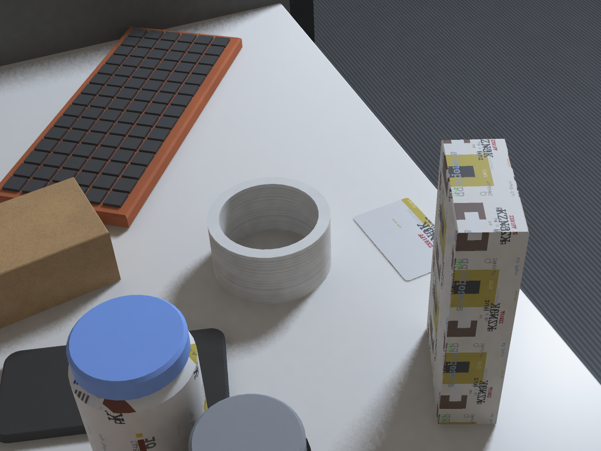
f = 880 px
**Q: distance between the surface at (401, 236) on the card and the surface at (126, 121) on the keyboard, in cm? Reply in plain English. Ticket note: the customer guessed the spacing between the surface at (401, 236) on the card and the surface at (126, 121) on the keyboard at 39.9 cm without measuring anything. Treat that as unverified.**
The distance is about 28.9 cm.

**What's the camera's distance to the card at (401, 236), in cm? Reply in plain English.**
The depth is 71.3 cm.

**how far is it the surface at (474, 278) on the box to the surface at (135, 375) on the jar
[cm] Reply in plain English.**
Just about 19 cm.

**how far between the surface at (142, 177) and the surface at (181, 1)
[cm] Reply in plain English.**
29.6 cm or so.

